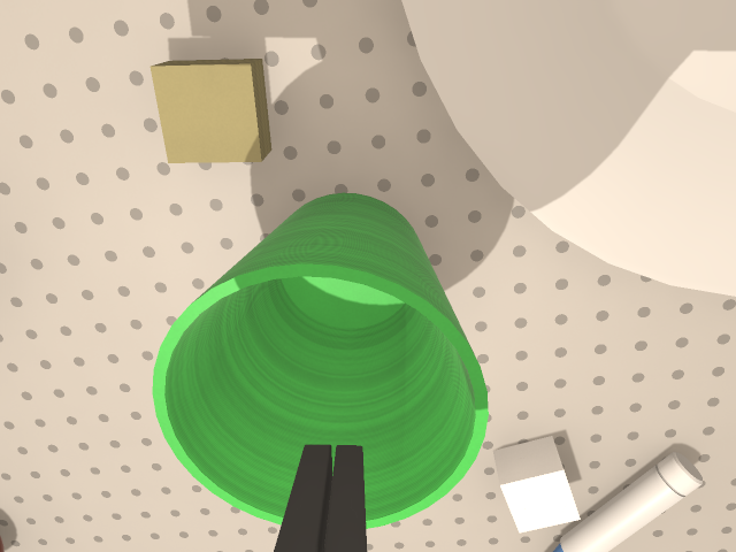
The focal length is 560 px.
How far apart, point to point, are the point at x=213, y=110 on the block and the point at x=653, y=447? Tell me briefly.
Roughly 8.8 inches.
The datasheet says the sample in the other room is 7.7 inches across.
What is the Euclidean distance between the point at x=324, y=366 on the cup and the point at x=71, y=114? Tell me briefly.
approx 4.8 inches
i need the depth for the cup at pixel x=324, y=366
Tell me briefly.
It's roughly 7.9 inches from the lens.
